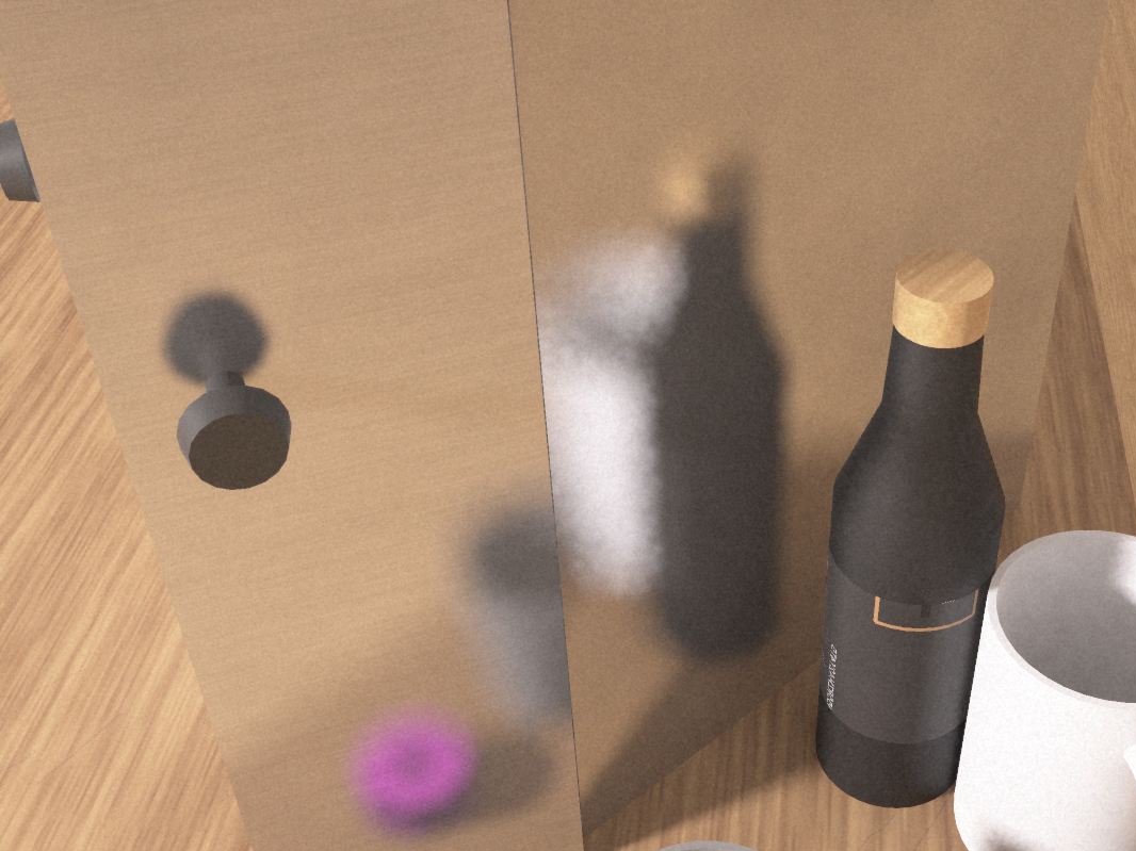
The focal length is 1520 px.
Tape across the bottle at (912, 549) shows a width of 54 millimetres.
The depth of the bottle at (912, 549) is 474 millimetres.
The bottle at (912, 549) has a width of 54 millimetres.
